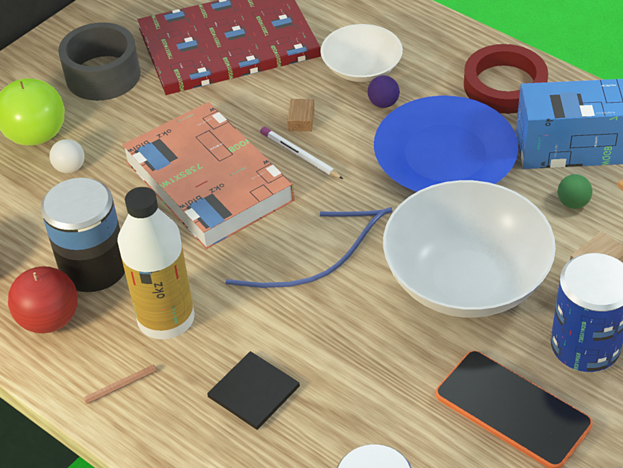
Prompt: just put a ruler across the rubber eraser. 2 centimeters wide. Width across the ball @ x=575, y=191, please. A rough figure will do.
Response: ~4 centimeters

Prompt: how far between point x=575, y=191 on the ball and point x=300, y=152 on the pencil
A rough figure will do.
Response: ~33 centimeters

